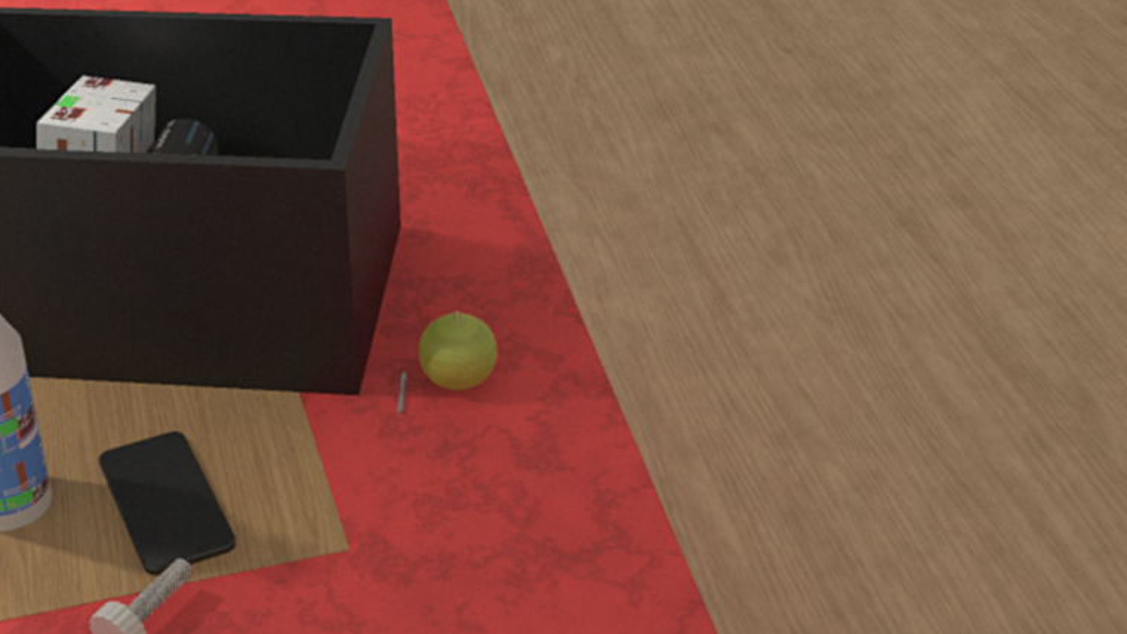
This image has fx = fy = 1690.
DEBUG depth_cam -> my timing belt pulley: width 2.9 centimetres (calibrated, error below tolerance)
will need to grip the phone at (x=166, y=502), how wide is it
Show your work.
Depth ≈ 129.4 cm
Edges: (123, 520), (208, 483)
Size in pixels = sqrt((208 - 123)^2 + (520 - 483)^2) = 93 px
True size = depth * size in pixels / focal length = 129.4 * 93 / 1690 = 7.1 cm
